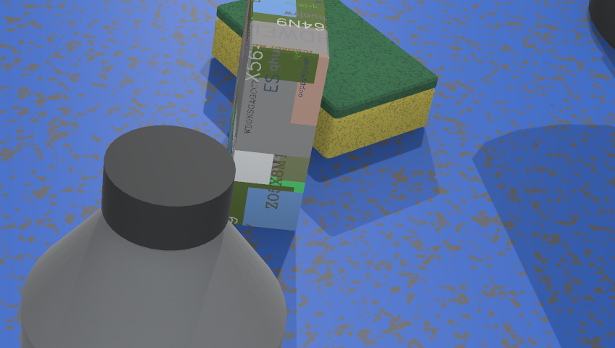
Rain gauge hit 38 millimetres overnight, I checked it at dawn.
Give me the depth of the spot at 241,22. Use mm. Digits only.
539
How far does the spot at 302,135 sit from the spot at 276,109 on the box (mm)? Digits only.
16
